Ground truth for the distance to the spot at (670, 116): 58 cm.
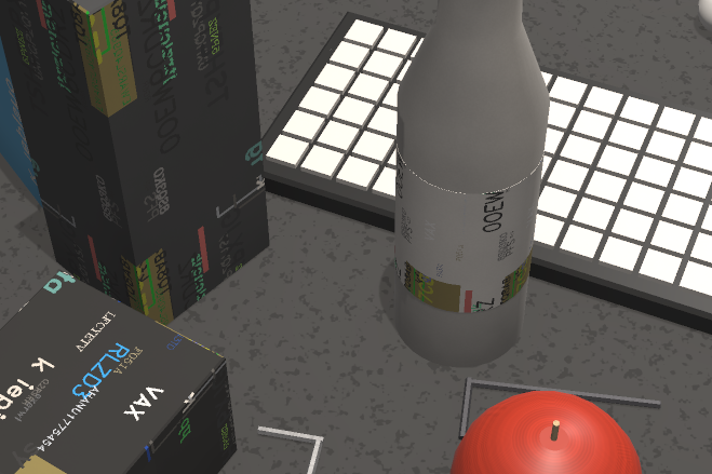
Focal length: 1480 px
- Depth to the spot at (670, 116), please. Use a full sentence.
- The camera is separated from the spot at (670, 116) by 58 cm.
